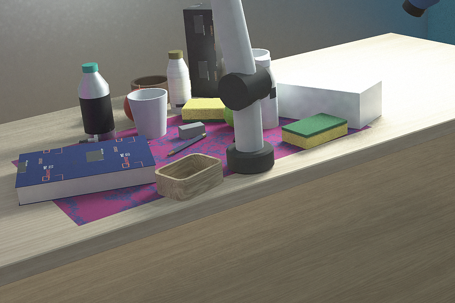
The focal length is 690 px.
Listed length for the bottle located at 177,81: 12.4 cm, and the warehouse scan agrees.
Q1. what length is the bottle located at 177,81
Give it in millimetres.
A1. 124

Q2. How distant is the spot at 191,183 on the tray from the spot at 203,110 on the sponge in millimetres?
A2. 357

